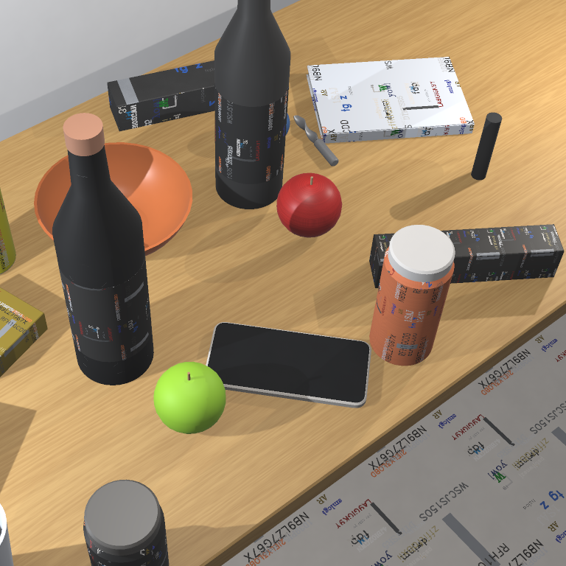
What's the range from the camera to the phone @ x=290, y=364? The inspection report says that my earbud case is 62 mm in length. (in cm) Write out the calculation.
Physical size ≈ 15.7 cm
Edge pixels: (209, 353), (368, 375)
Size in the image = √((368 − 209)² + (375 − 353)²) = 161 px
Focal length ≈ 1020 px
Depth = focal length × physical size ÷ size in the image = 1020 × 15.7 ÷ 161 = 99.5 cm
